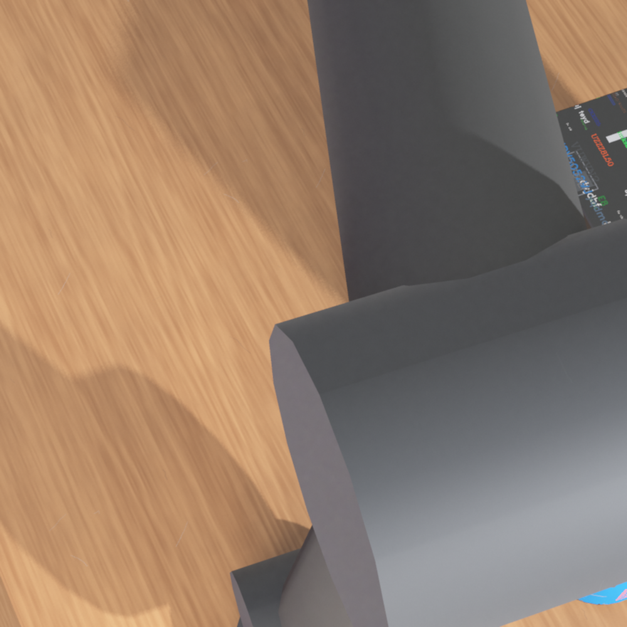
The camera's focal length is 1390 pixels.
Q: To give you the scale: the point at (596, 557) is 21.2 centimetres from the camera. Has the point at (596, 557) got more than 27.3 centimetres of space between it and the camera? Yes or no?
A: no
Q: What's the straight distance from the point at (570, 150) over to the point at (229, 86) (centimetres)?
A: ~22.3 centimetres
